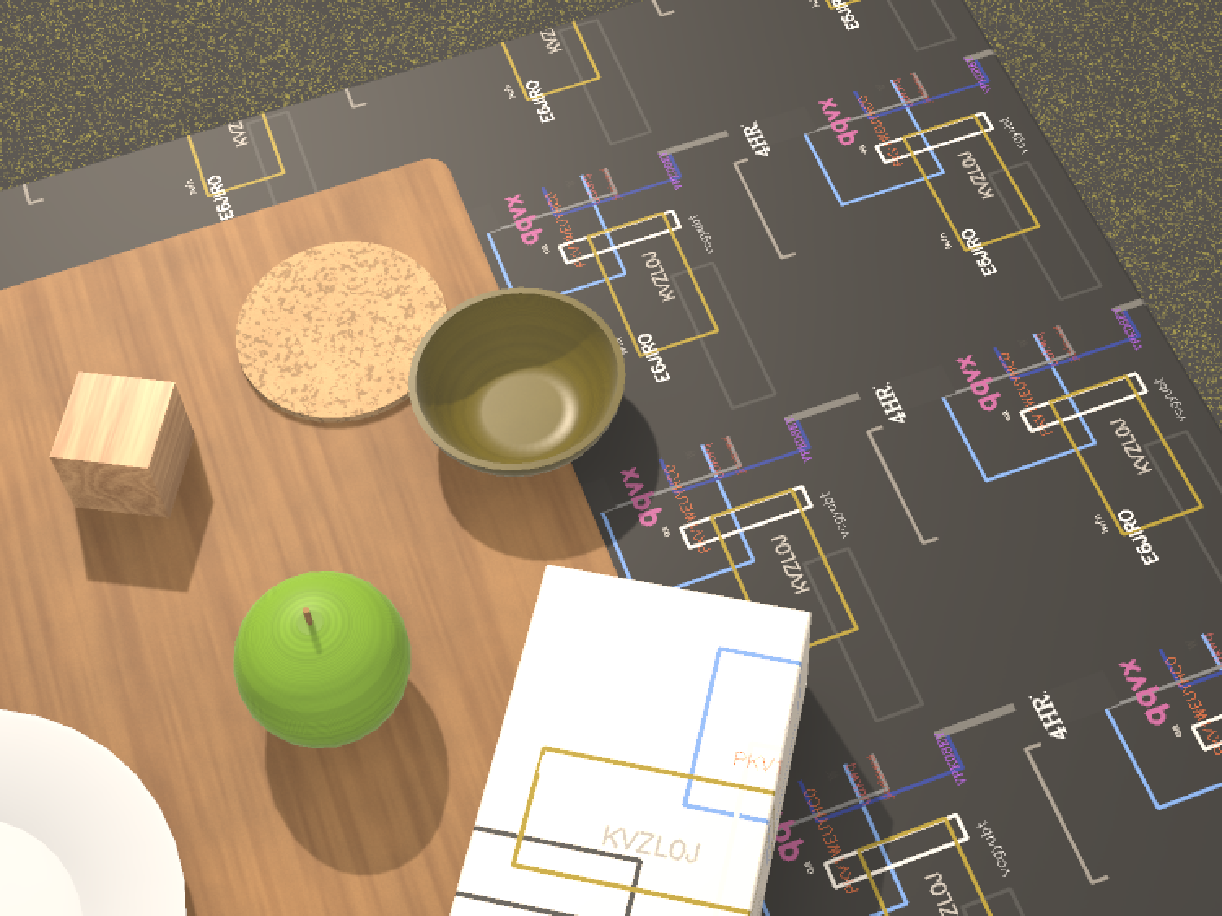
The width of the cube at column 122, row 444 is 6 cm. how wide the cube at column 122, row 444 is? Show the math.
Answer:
Actual size ≈ 6.0 cm, as given
There's nothing to calculate: the width is 6.0 cm.
